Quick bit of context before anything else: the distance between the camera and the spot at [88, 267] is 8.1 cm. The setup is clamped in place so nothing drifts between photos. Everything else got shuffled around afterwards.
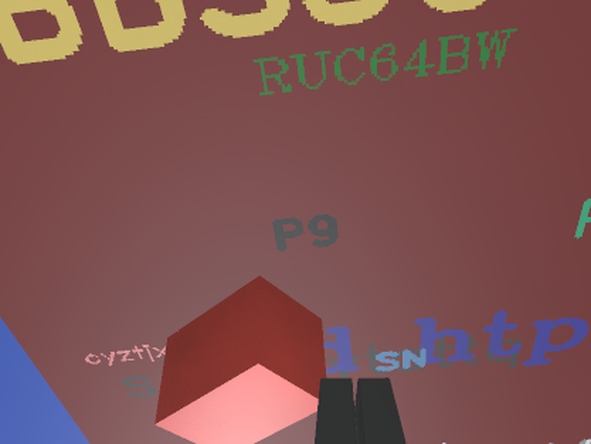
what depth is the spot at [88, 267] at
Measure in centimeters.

8.1

